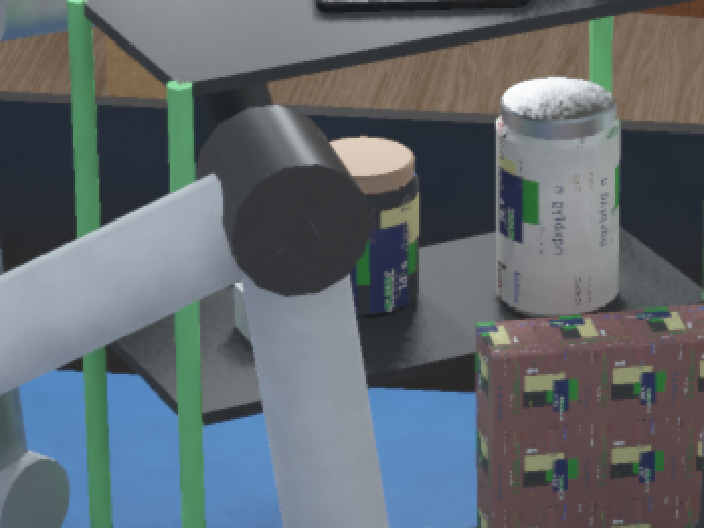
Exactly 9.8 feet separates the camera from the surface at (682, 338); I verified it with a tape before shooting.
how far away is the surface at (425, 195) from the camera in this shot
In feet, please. 12.2
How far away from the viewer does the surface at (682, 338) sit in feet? 9.8
